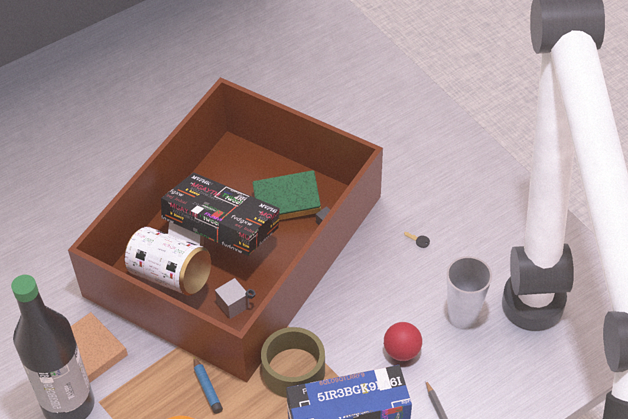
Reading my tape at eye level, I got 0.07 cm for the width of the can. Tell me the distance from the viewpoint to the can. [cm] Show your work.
0.07 cm can't be right, so I'll go by the picture.
True size: about 7.2 cm
Edge pixels: (158, 284), (176, 237)
Size in pixels = sqrt((176 - 158)^2 + (284 - 237)^2) = 50 px
Focal length: about 1190 px
Depth = focal length * true size / size in pixels = 1190 * 7.2 / 50 = 171.4 cm
